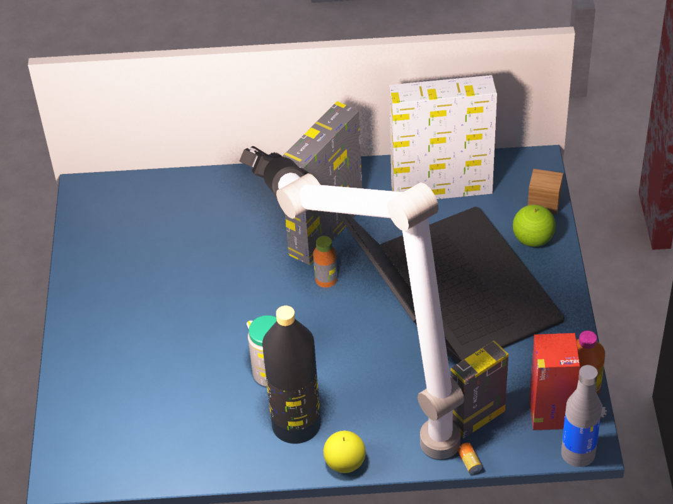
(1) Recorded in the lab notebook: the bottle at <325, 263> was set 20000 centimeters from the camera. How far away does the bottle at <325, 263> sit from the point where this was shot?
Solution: Roughly 302 centimeters. The 20000 centimeters figure must have the wrong number or unit.
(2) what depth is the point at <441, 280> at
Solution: 306 centimeters.
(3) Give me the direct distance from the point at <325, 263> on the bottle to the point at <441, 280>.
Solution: 23 centimeters.
